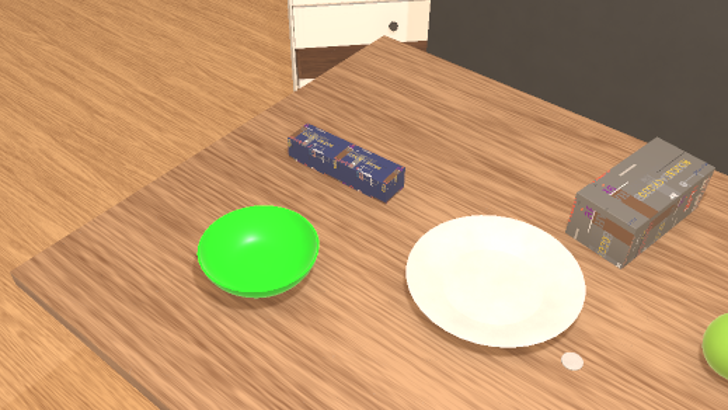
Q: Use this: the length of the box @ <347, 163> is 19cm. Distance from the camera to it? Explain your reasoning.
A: True size ≈ 19.0 cm (your figure)
Endpoints: (291, 135), (402, 189)
Size in pixels = √((402 - 291)² + (189 - 135)²) = 123 px
Focal length ≈ 720 px
Distance = focal length · true size / size in pixels = 720 · 19.0 / 123 = 111.2 cm
